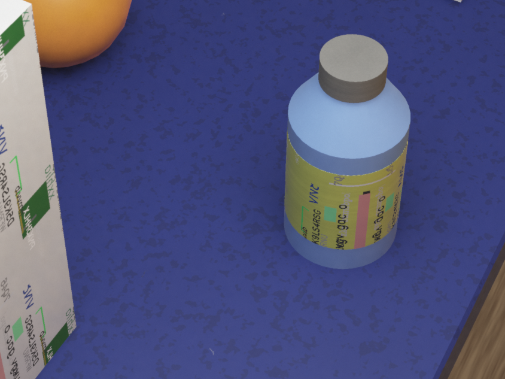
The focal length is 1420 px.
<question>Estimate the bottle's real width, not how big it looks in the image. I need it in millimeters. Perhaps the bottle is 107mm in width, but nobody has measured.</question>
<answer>roughly 54mm</answer>
